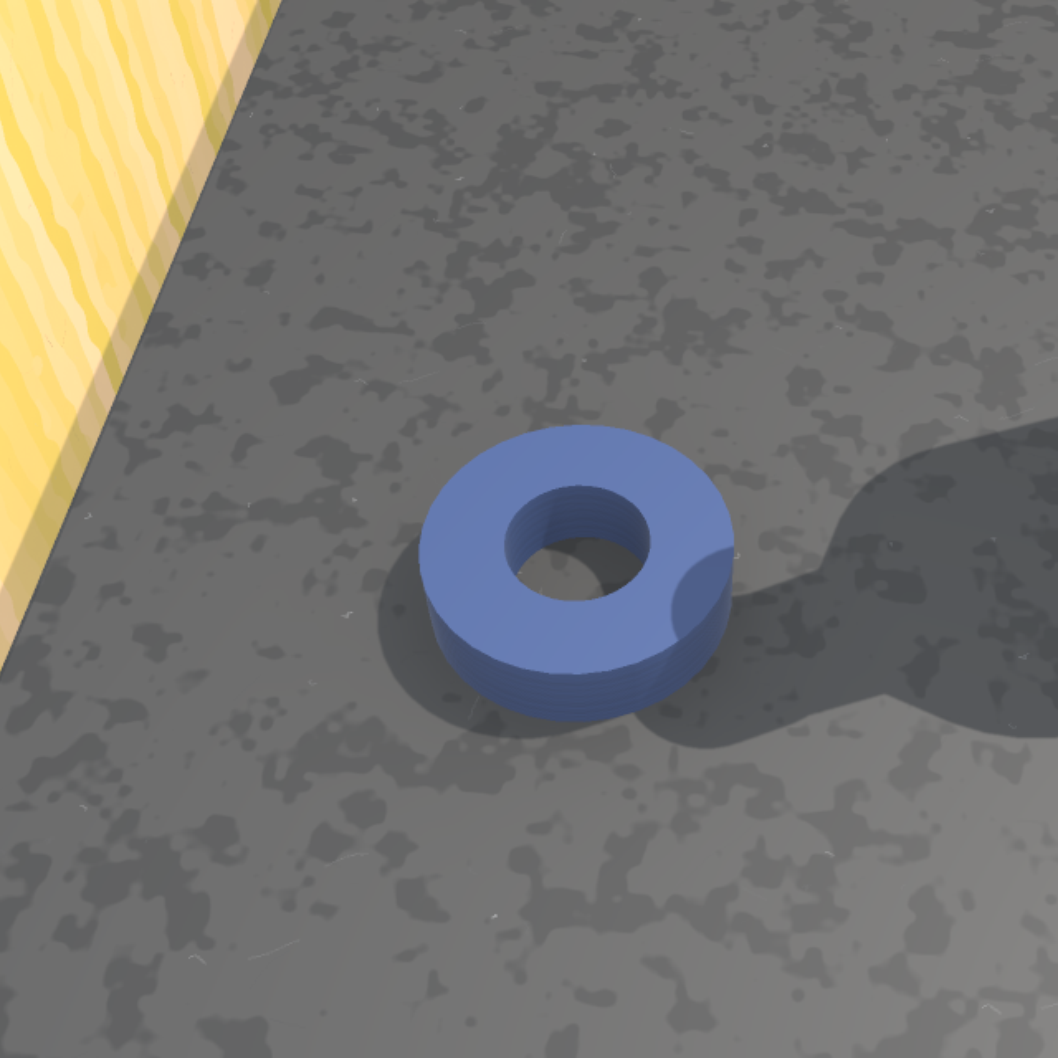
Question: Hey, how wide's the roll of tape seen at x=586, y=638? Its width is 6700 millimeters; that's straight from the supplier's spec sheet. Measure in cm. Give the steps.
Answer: 6700 millimeters can't be right, so I'll go by the picture.
Distance from the camera ≈ 32.7 cm
Edge pixels: (420, 573), (731, 573)
Span in the image = 731 − 420 = 311 px
Focal length ≈ 1520 px
Real span = distance from the camera × span in the image ÷ focal length = 32.7 × 311 ÷ 1520 = 6.7 cm
